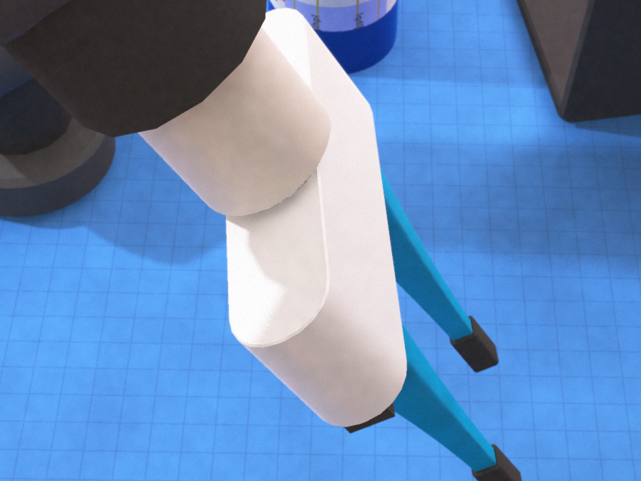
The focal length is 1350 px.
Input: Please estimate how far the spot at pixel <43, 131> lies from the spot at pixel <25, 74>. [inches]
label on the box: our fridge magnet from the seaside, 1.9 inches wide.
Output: 2.2
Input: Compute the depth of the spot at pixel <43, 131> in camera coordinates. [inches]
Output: 31.8
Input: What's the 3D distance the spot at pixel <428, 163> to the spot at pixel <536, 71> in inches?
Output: 4.5
